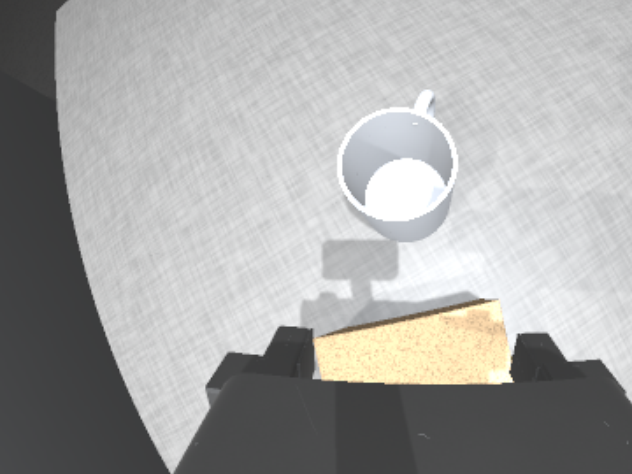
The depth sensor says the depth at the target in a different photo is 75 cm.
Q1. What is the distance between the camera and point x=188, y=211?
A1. roughly 40.4 cm

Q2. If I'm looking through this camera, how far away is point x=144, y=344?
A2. roughly 39.9 cm

